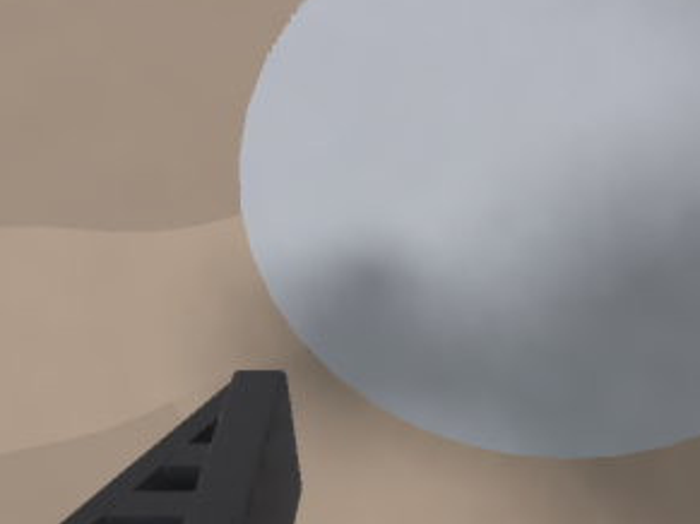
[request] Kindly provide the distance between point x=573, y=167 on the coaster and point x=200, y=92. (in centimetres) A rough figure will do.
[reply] 6 centimetres
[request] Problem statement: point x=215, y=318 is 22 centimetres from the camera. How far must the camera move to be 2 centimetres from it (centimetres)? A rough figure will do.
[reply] 20 centimetres
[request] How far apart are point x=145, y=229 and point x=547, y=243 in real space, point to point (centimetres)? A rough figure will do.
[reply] 7 centimetres
